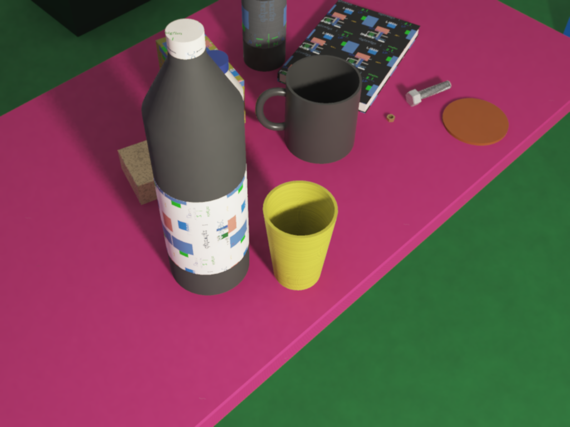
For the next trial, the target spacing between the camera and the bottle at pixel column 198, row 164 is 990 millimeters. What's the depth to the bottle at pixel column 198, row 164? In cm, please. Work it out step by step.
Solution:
Physical span ≈ 8.4 cm
Edges: (150, 158), (245, 155)
Span in the image = sqrt((245 - 150)^2 + (158 - 155)^2) = 95 px
Focal length ≈ 720 px
Depth = focal length * physical span / span in the image = 720 * 8.4 / 95 = 63.7 cm
